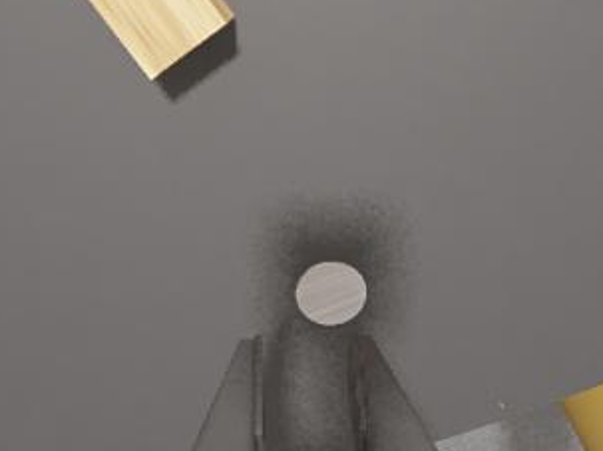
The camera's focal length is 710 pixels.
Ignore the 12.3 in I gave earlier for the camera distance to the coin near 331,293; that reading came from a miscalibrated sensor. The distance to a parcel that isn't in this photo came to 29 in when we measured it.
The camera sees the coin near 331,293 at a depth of 9.7 in.
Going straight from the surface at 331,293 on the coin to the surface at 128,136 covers 3.5 in.
